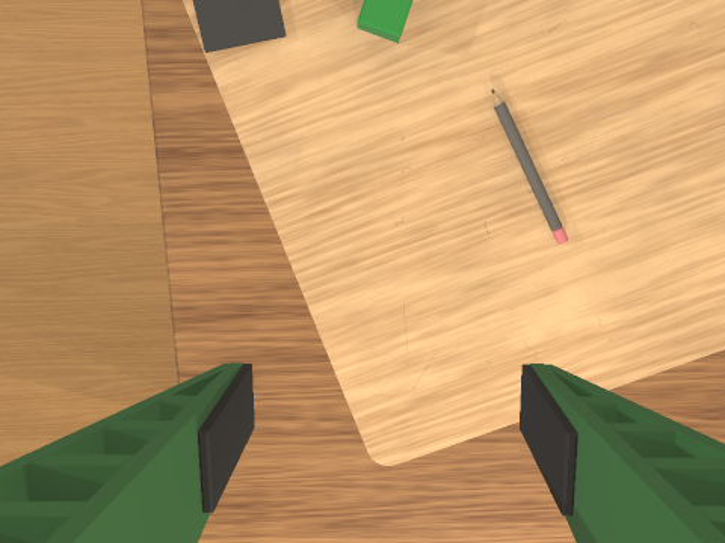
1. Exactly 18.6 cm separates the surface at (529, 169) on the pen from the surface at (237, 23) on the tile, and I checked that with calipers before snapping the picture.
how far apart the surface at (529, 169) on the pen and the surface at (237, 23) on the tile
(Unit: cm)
18.6 cm
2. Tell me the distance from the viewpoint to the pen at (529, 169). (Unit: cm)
~35.4 cm
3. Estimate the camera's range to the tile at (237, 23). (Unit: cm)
~34.2 cm
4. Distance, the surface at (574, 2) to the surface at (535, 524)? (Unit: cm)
~33 cm
